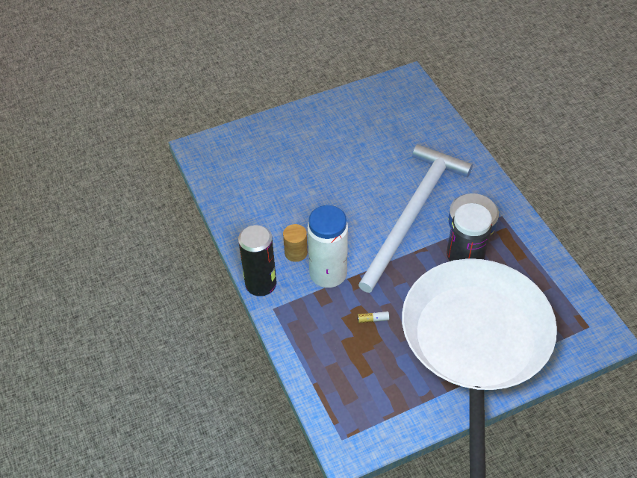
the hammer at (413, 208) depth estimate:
149 centimeters
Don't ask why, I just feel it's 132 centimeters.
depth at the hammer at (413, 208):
149 centimeters
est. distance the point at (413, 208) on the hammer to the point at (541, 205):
112 centimeters
